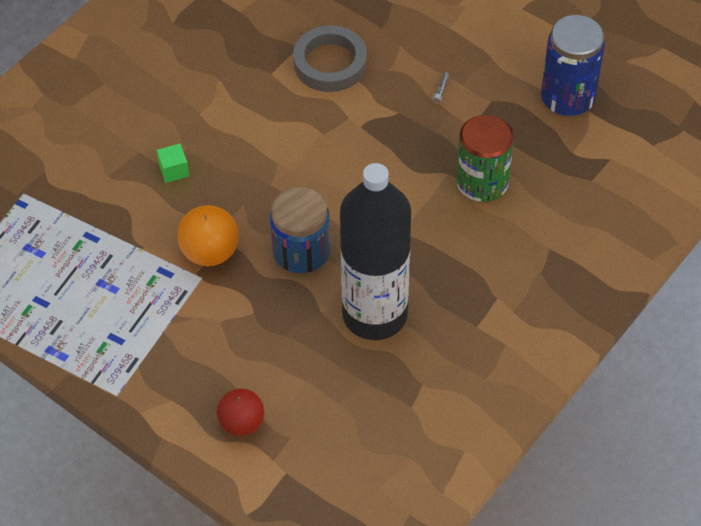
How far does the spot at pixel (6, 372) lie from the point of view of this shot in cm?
I'd say 314 cm.

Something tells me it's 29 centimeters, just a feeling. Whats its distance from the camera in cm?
The spot at pixel (6, 372) sits about 314 cm away.

